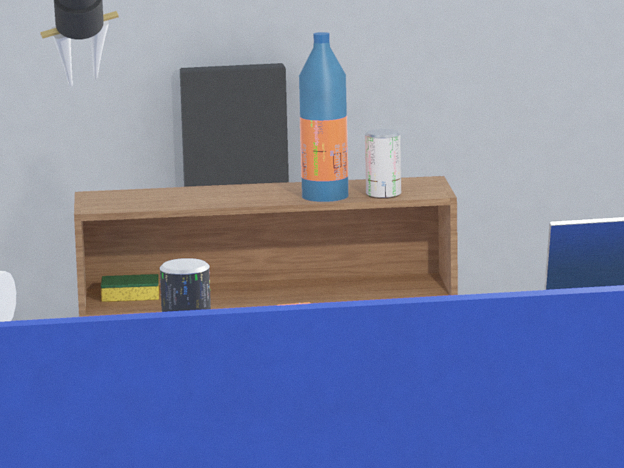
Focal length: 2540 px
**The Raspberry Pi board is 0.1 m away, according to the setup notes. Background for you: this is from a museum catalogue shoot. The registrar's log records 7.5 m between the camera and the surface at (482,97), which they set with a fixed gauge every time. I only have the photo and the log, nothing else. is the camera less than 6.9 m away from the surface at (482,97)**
no

